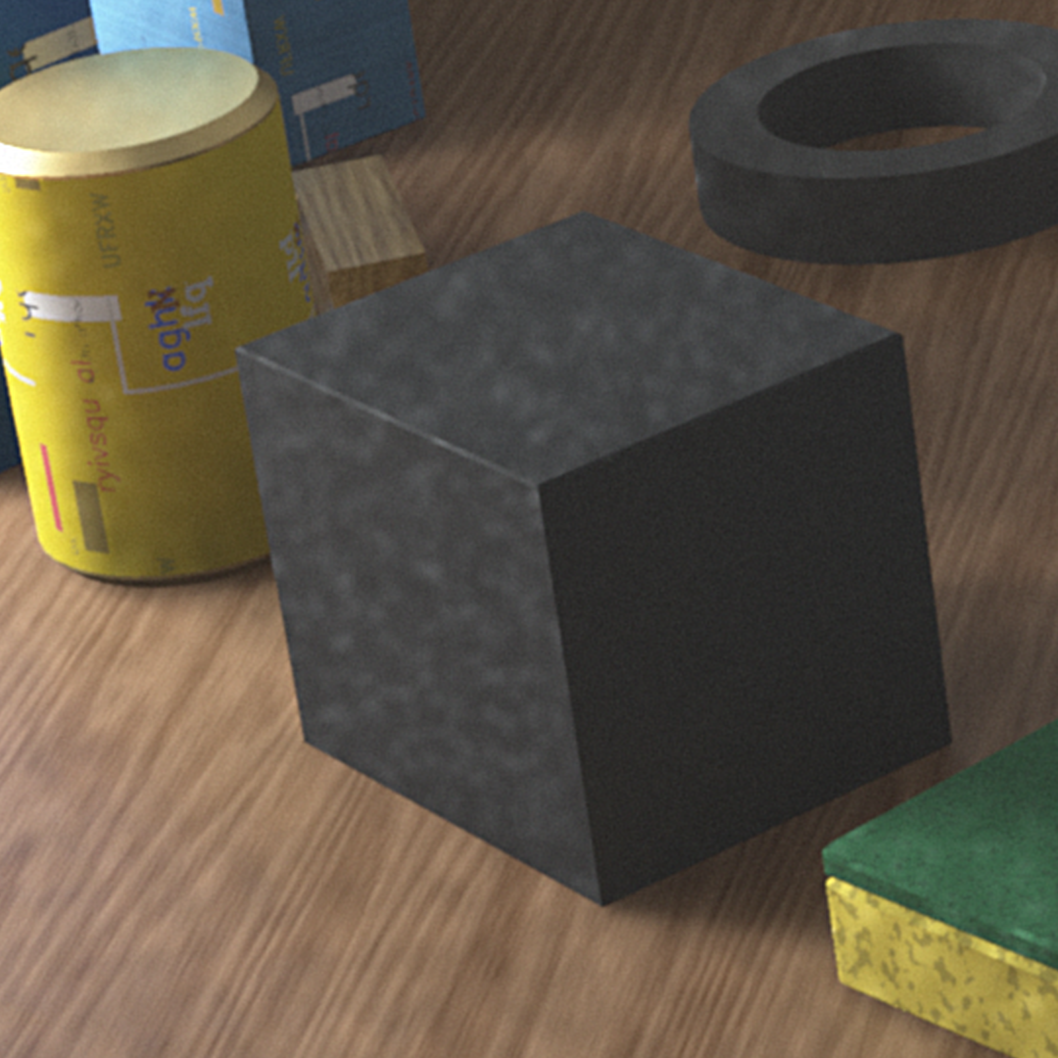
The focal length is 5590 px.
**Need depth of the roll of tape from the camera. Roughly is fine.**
Around 142cm.

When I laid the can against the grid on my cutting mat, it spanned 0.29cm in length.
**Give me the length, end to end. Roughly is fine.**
That 0.29cm doesn't fit this picture. I'd estimate 13cm.

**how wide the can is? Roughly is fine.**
Around 7cm.

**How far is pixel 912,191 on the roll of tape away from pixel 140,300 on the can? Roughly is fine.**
Around 24cm.

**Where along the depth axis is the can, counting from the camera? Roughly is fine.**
Around 127cm.

